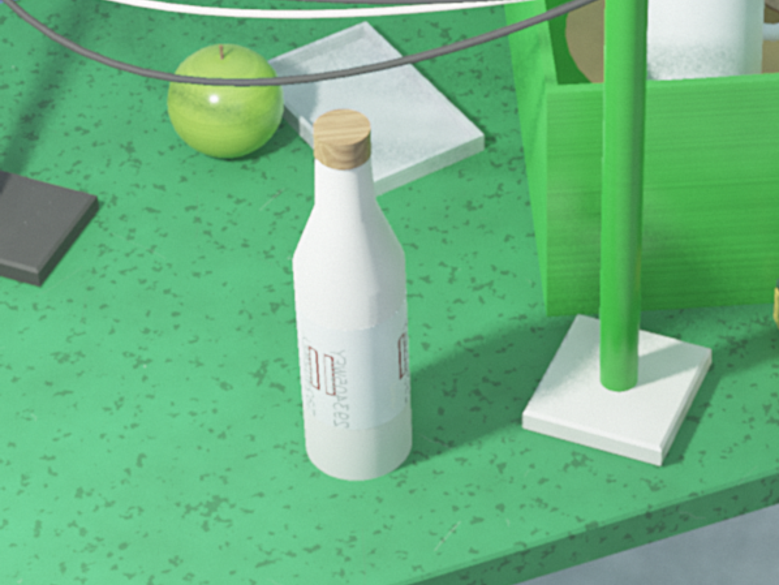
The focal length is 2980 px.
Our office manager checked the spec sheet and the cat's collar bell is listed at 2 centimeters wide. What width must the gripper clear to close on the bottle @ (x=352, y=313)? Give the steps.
Distance ~ 160.1 cm
Edge pixels: (296, 297), (405, 291)
Size in pixels = sqrt((405 - 296)**2 + (297 - 291)**2) = 109 px
Actual size = distance * size in pixels / focal length = 160.1 * 109 / 2980 = 5.9 cm
